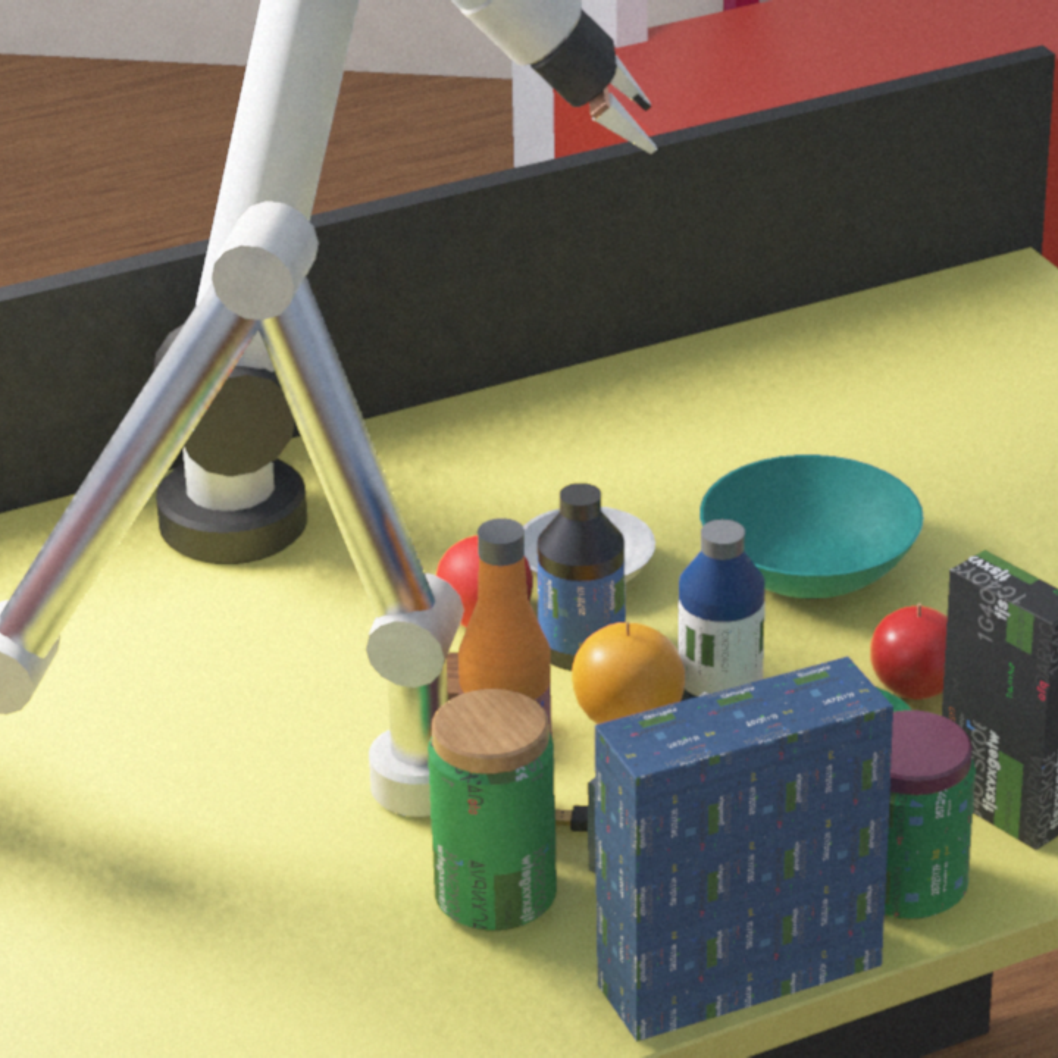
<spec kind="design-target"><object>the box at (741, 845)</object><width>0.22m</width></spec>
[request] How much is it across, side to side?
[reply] Approximately 0.18m.
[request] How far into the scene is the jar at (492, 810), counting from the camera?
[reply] Depth: 2.2m.
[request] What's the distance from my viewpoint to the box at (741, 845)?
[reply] Roughly 2.12m from the viewpoint.
